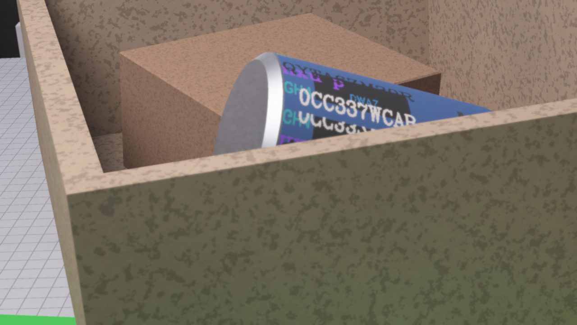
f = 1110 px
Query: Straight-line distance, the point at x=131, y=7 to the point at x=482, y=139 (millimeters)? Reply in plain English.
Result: My estimate is 394 millimeters.
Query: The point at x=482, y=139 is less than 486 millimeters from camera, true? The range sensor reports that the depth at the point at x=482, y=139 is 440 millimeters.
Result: Yes.
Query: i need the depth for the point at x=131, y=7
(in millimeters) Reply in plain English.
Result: 810 millimeters from the camera.
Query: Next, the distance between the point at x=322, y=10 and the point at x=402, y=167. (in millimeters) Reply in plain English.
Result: 433 millimeters
